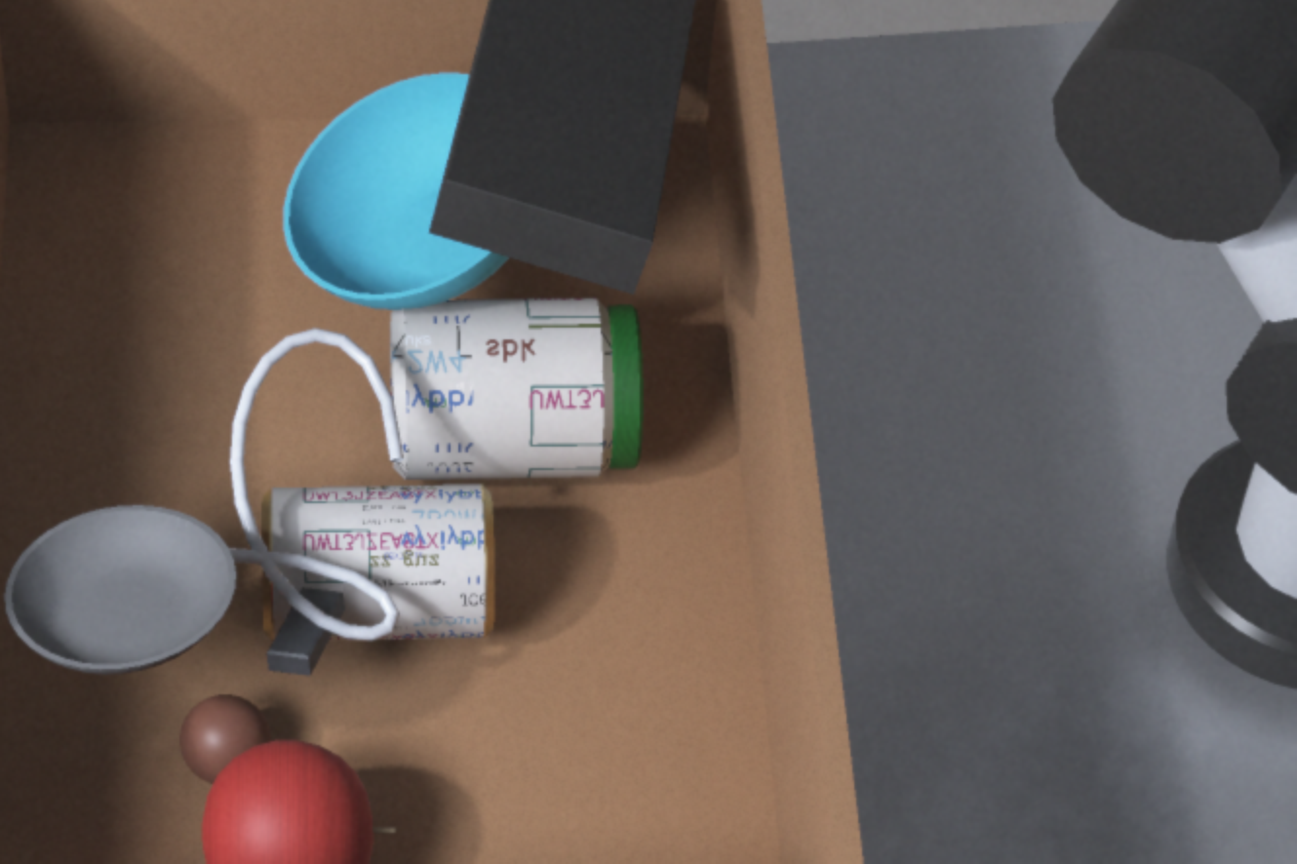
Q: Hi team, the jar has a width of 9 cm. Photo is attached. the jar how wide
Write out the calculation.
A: True size ≈ 9.0 cm (given)
There's nothing to calculate: the width is 9.0 cm.
